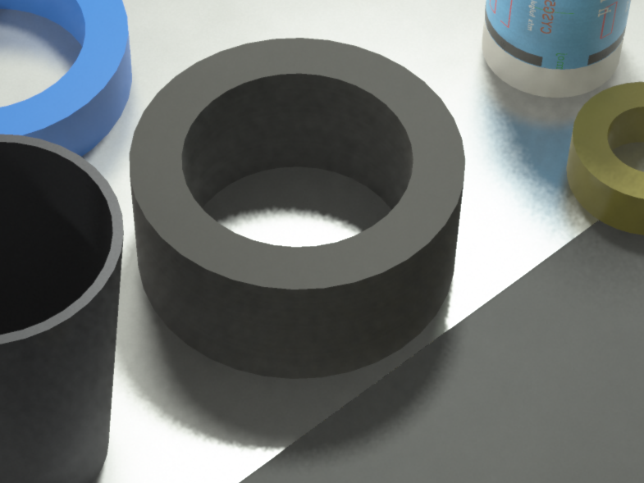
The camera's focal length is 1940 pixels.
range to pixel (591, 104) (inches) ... 27.3
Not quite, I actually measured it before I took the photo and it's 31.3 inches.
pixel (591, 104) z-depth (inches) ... 31.3
